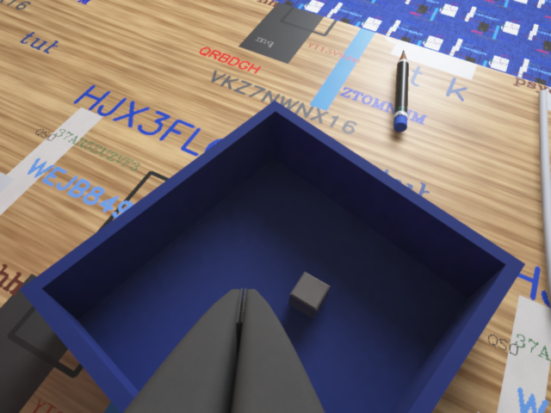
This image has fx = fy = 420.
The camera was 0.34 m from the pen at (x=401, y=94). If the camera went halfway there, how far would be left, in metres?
0.17

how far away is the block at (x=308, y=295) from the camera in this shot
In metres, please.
0.233

